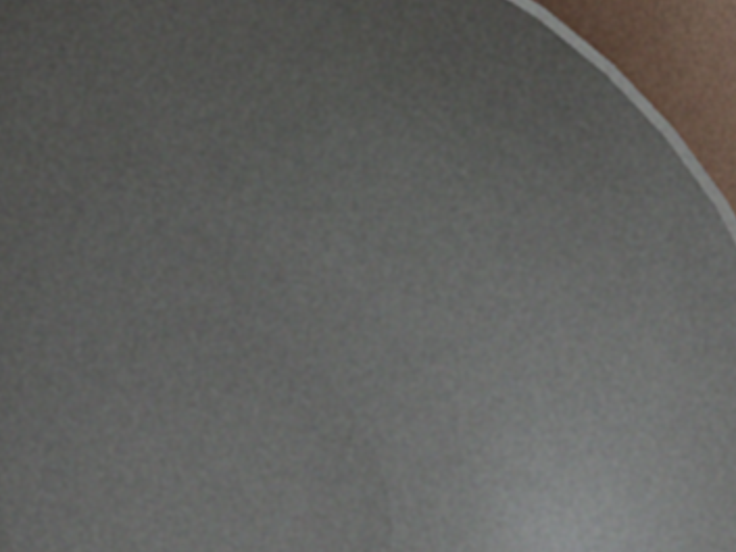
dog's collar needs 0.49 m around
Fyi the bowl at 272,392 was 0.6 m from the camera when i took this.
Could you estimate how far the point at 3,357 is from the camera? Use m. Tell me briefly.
0.572 m.
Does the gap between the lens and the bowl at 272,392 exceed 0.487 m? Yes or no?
Yes
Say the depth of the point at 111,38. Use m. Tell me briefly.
The depth is 0.584 m.
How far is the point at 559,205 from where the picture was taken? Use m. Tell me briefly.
0.611 m.
